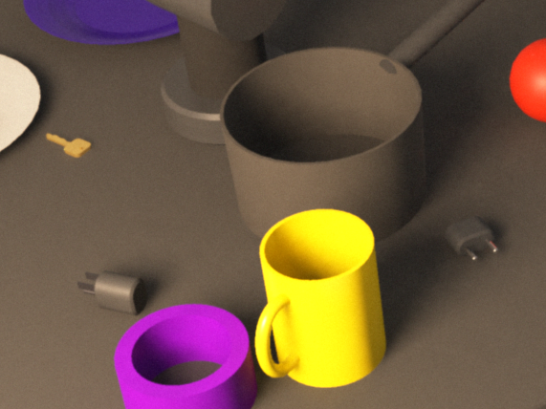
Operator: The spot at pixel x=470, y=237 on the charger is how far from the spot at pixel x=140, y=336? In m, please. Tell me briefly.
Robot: ~0.28 m
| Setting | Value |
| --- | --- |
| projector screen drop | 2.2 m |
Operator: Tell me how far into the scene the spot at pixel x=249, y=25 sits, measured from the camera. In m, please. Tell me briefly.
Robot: 1.49 m from the camera.
